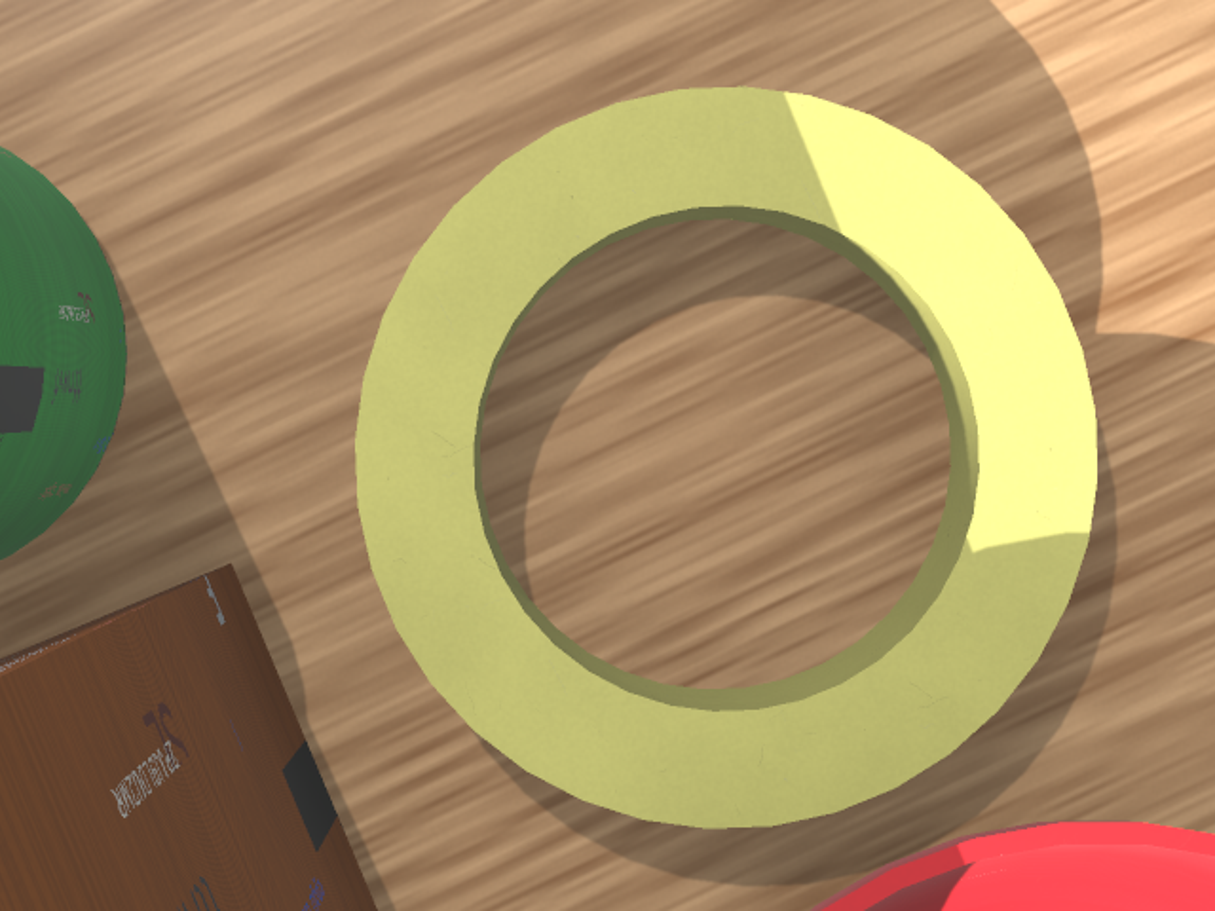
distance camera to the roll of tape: 0.318 meters
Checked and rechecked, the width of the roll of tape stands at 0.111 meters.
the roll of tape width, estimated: 0.111 meters
